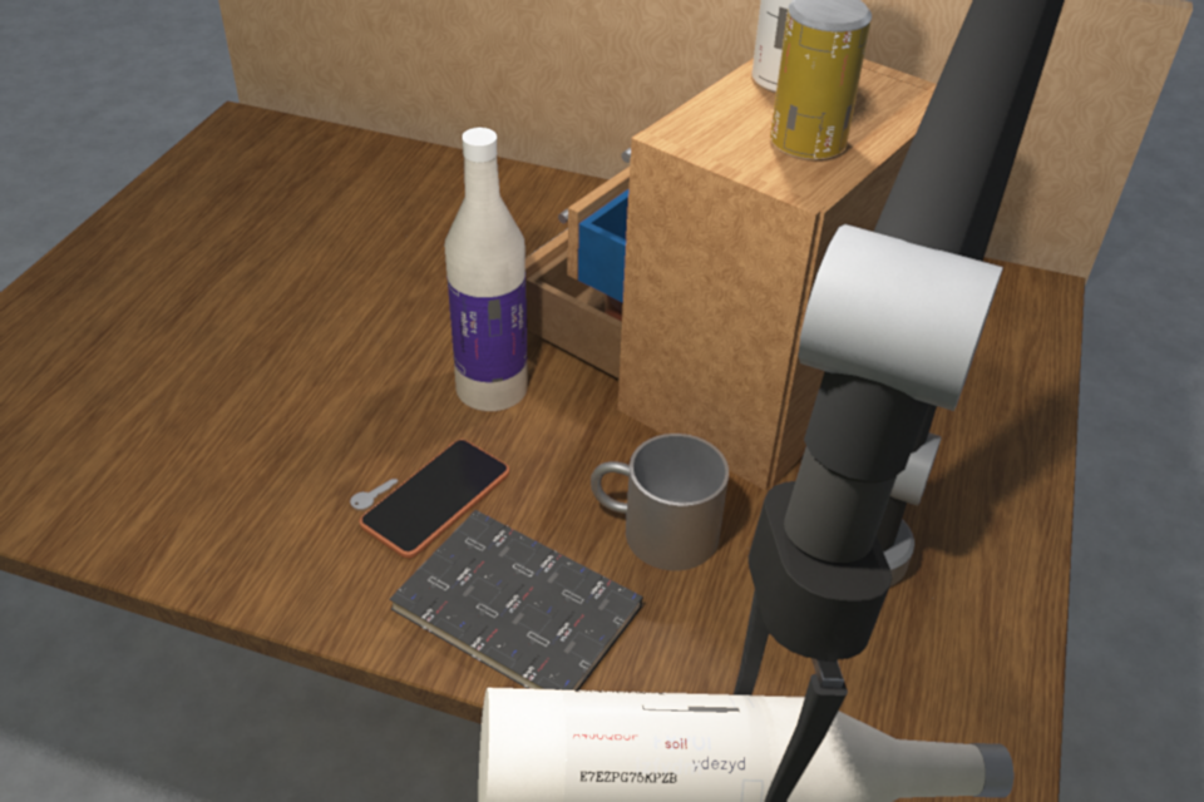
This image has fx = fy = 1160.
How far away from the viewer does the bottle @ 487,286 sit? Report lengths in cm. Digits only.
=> 110
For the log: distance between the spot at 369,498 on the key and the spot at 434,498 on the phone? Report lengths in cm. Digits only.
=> 6.3
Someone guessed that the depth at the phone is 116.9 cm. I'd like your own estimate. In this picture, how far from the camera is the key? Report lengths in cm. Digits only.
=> 111.3
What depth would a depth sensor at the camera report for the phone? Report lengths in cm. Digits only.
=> 110.9
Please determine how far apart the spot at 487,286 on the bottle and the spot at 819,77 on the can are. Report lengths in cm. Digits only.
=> 36.4
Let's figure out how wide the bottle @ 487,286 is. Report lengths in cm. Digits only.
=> 7.4
